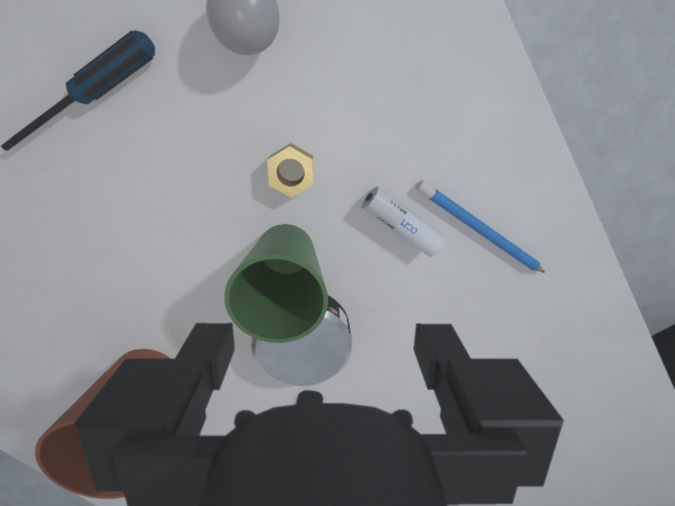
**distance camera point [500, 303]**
About 34.8cm

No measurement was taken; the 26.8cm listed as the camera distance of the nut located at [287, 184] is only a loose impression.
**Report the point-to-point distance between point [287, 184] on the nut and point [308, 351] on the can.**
About 14cm

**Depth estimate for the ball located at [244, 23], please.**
About 21.1cm

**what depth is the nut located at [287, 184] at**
About 28cm

